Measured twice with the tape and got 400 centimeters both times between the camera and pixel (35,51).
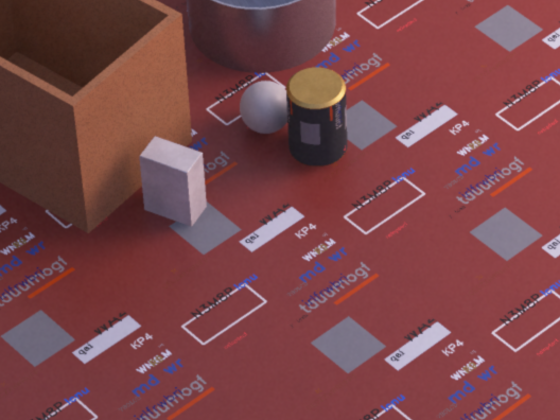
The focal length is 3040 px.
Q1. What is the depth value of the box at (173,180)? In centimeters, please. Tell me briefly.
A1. Depth: 376 centimeters.

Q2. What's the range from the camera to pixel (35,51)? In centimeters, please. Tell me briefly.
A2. According to the information above, 400 centimeters.

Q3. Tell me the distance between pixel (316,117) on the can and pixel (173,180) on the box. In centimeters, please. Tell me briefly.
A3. Straight line: 20 centimeters.

